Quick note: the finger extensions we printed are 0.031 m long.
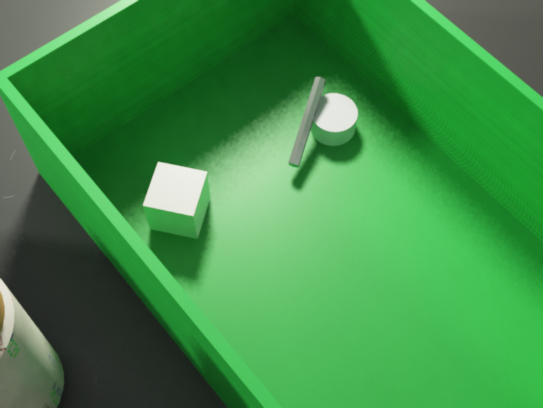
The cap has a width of 0.032 m.
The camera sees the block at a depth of 0.561 m.
